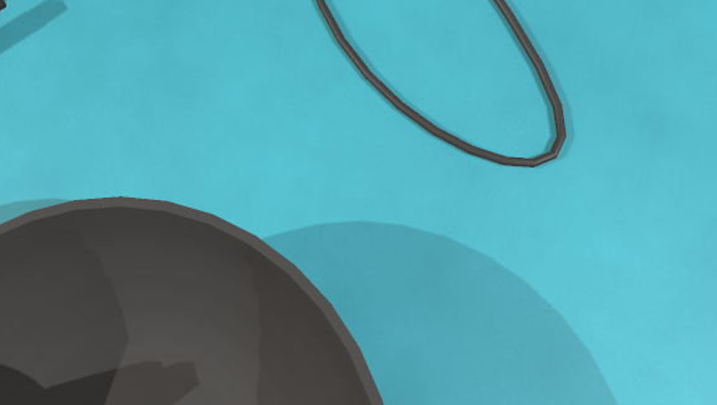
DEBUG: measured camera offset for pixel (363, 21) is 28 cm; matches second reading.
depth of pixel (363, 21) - 28 cm
